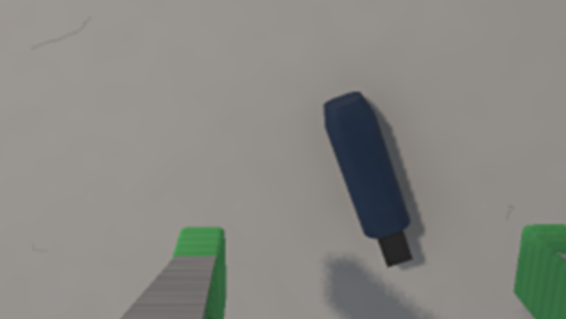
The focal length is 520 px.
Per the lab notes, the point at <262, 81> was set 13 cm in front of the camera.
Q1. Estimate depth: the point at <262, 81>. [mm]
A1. 130 millimeters

